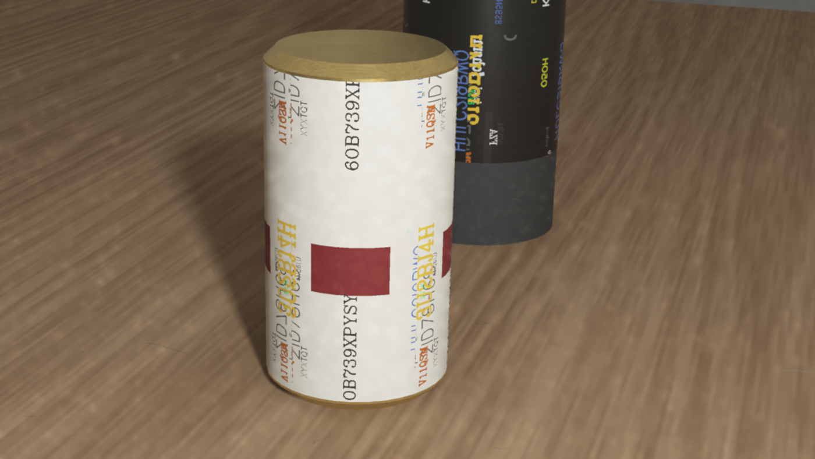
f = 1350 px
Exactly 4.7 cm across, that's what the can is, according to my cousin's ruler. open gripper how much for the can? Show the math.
True span = 4.7 cm (given)
No estimate is needed, so the answer is 4.7 cm.
